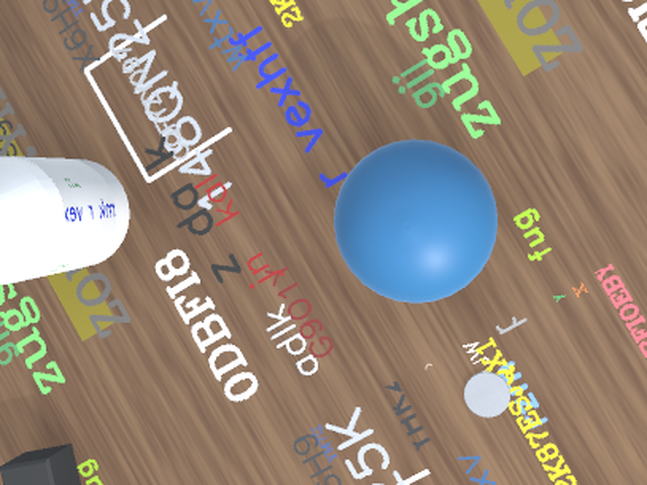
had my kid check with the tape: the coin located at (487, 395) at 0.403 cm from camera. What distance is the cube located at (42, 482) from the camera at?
0.422 meters
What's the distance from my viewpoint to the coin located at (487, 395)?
0.403 cm can't be right. It looks like about 0.403 meters.
